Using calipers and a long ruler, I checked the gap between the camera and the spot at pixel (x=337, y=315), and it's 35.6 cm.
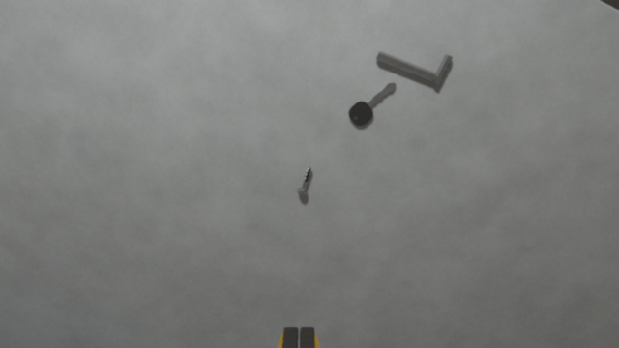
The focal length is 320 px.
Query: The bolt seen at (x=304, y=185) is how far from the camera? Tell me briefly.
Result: 29.1 cm from the camera.
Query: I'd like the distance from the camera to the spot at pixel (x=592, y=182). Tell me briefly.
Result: 28.4 cm.
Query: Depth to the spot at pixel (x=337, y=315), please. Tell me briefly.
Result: 35.6 cm, going by the figure you gave.
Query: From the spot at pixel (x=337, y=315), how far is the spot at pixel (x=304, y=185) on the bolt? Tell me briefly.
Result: Straight line: 16.5 cm.
